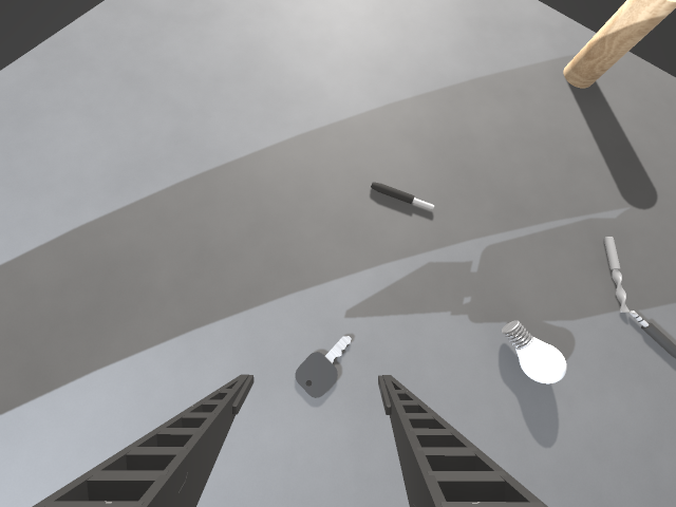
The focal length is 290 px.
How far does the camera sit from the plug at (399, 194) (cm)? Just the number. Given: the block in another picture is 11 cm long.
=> 22.7
